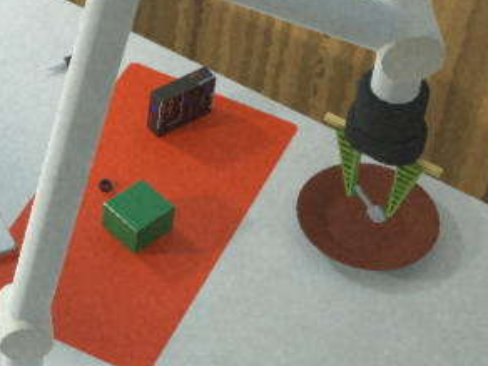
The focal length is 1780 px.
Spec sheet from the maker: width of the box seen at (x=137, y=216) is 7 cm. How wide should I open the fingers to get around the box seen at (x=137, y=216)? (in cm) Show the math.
Actual size ≈ 7.0 cm (from the question)
There's nothing to calculate: the width is 7.0 cm.
